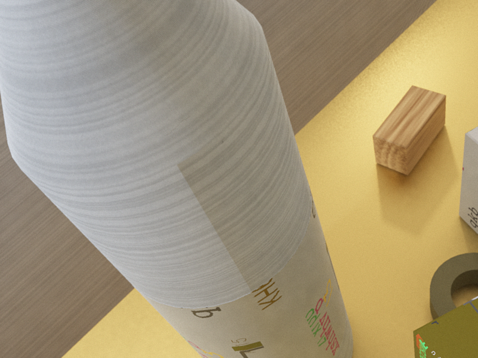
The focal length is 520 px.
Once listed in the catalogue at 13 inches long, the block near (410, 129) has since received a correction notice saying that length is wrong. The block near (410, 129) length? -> 2.6 inches
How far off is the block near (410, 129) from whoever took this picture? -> 14.8 inches
